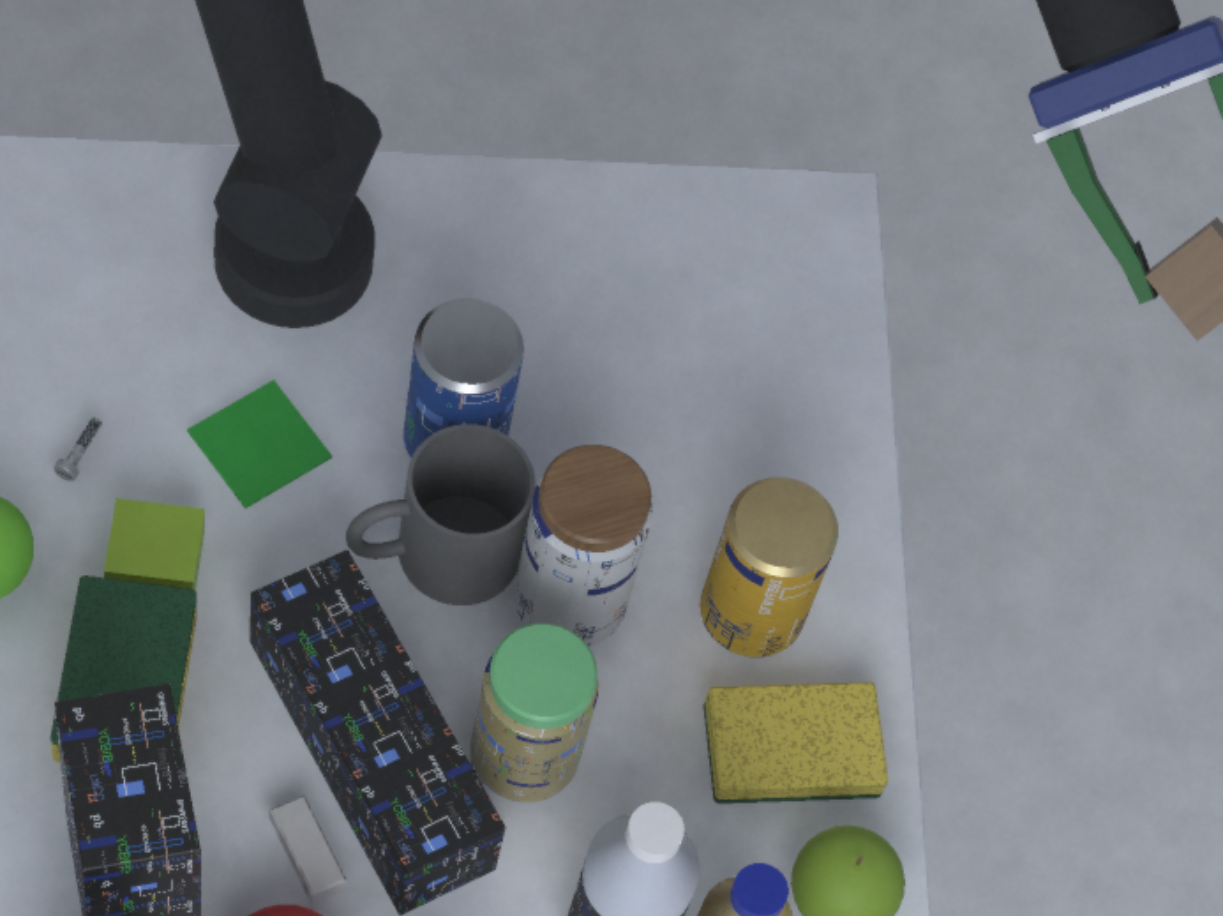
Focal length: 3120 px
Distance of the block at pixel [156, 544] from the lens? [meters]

Maybe 1.89 m.

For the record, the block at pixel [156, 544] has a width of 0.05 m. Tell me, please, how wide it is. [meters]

0.05 m

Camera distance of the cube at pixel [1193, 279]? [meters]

That's 1.55 m.

